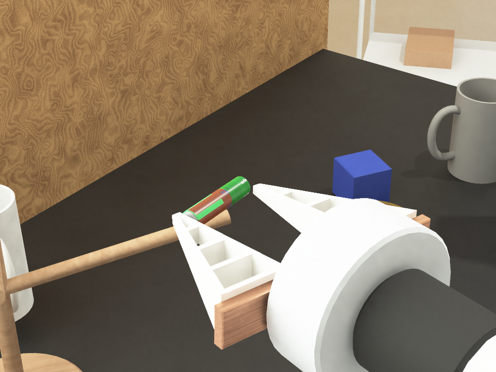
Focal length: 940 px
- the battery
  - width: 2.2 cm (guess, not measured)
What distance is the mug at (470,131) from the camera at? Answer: 109.4 cm
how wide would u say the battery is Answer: 1 cm
